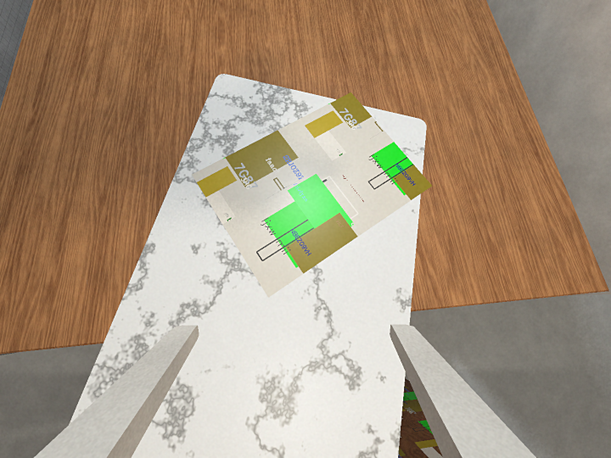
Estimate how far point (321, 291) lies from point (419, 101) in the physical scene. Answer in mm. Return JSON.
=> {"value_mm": 368}
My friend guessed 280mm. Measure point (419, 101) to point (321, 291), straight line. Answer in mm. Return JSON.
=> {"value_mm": 368}
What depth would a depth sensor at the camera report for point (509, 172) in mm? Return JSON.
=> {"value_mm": 412}
